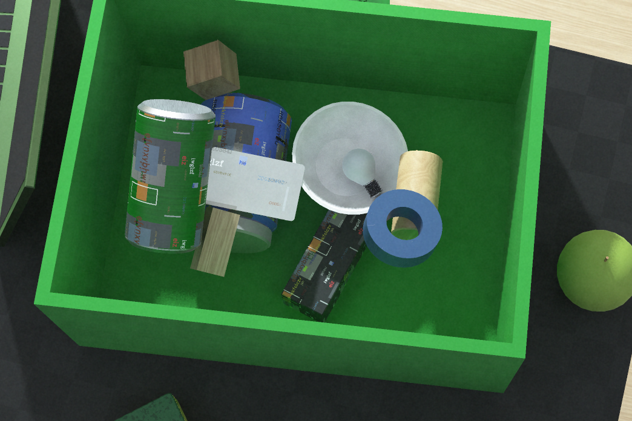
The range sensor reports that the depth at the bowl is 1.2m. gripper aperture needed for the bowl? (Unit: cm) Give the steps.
Distance = 120.0 cm (given)
Opposite edges: (294, 140), (397, 172)
Span in the image = √((397 - 294)² + (172 - 140)²) = 108 px
Focal length ≈ 1270 px
Physical span = distance · span in the image / focal length = 120.0 · 108 / 1270 = 10.2 cm
